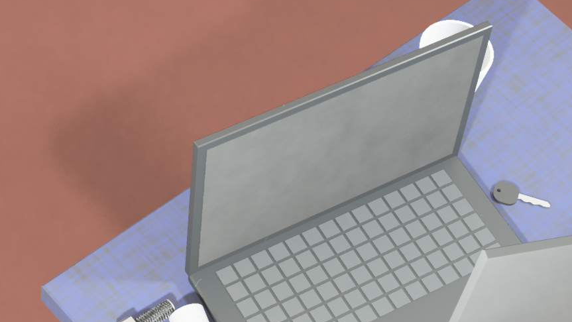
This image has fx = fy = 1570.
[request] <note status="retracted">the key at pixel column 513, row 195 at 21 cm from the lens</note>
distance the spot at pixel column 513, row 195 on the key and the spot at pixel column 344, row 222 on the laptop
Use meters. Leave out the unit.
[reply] 0.18
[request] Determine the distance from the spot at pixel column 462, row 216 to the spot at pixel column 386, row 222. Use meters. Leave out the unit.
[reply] 0.08
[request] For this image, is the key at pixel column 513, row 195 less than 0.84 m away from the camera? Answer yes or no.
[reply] No.
